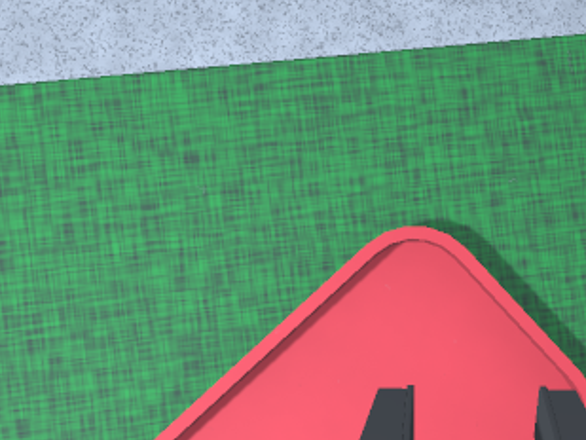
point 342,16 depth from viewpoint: 107.7 cm
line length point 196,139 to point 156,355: 13.1 cm
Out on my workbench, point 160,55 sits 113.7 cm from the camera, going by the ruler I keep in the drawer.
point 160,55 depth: 113.7 cm
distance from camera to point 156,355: 35 cm
